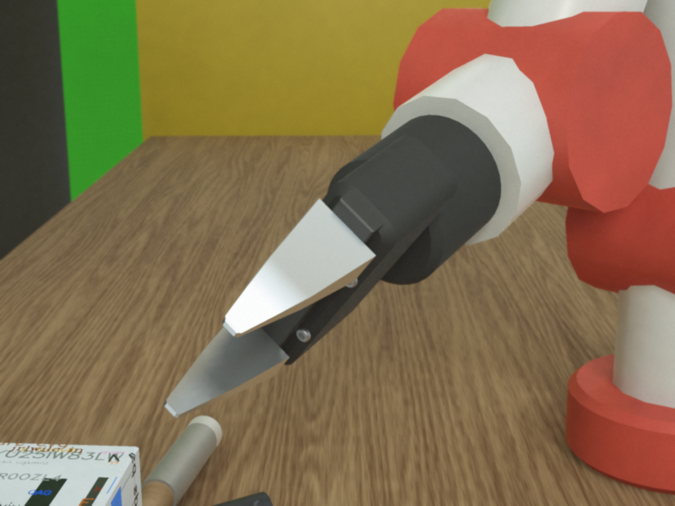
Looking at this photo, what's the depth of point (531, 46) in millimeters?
395 millimetres.
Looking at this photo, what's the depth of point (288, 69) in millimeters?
1538 millimetres.
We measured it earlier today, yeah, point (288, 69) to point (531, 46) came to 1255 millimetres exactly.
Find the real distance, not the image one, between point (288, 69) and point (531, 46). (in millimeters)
1255 millimetres.
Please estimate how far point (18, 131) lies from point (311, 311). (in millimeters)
1193 millimetres.
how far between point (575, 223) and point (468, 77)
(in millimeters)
138 millimetres.
